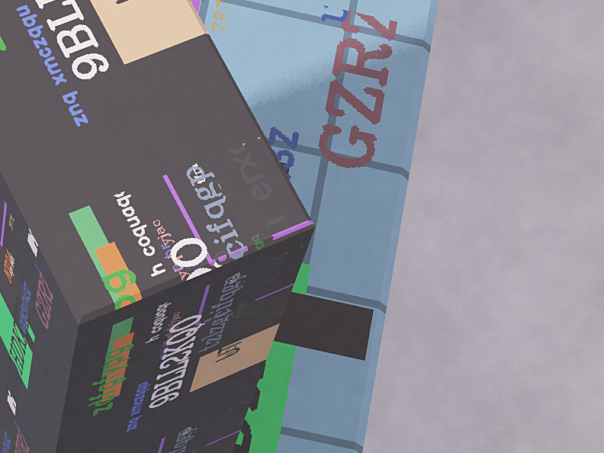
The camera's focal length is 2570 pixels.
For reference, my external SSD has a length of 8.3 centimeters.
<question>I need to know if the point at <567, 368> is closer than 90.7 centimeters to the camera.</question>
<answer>no</answer>
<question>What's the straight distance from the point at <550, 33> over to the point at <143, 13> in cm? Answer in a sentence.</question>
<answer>The vector from the point at <550, 33> to the point at <143, 13> has a length of 95.2 centimeters.</answer>
